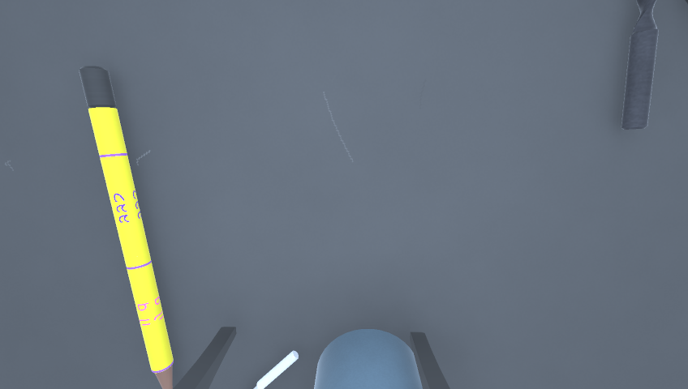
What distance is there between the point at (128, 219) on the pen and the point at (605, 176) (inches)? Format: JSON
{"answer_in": 7.5}
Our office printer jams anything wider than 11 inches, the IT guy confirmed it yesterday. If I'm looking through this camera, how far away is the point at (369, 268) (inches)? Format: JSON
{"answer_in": 4.9}
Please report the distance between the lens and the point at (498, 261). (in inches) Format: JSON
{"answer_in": 4.9}
